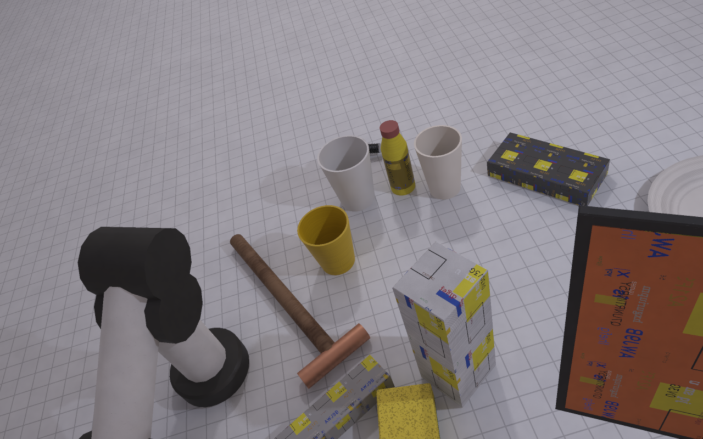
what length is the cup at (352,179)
Somewhere around 12.7 cm.
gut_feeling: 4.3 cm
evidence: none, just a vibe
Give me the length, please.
I'd say 12.7 cm.
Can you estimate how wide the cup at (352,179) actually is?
My estimate is 7.6 cm.
